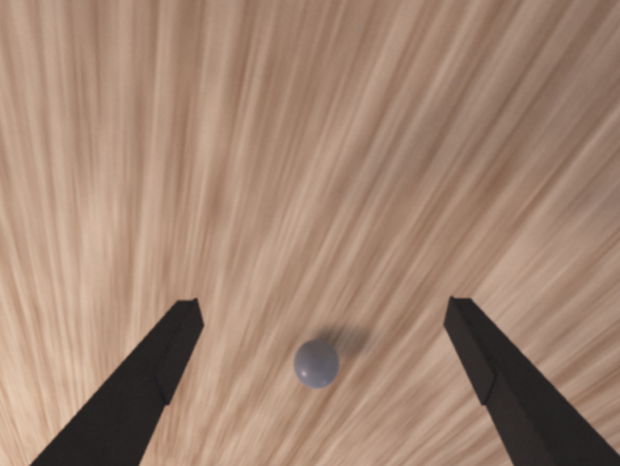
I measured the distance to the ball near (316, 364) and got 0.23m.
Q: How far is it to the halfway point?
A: 0.115m
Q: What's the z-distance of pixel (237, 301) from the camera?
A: 0.255m
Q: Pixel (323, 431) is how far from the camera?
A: 0.325m
